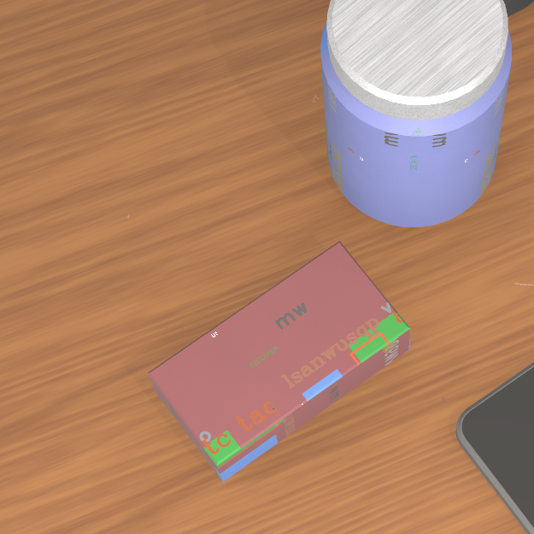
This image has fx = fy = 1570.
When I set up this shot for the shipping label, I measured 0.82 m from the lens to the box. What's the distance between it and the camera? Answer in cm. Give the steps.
Depth = 82.0 cm (given)
Answer: 82.0 cm
